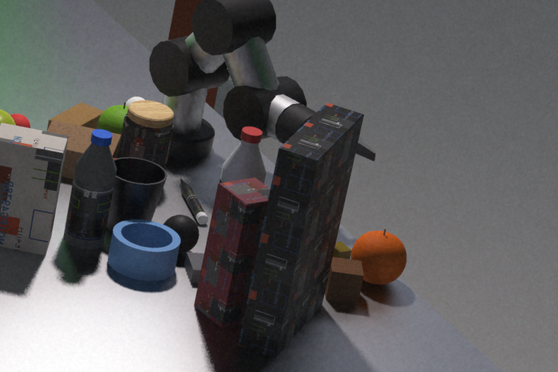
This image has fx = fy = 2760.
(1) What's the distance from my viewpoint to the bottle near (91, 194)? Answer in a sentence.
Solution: The bottle near (91, 194) has a depth from the camera of 4 metres.
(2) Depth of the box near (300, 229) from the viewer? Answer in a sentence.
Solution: Seen from the camera, the box near (300, 229) lies at a depth of 3.76 metres.
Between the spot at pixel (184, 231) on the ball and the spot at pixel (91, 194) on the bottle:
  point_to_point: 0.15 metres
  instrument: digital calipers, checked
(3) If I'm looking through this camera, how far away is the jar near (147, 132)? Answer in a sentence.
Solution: The camera sees the jar near (147, 132) at a depth of 4.14 metres.
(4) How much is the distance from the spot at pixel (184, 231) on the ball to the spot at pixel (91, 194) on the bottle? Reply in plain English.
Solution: Straight-line distance, the spot at pixel (184, 231) on the ball to the spot at pixel (91, 194) on the bottle: 0.15 metres.
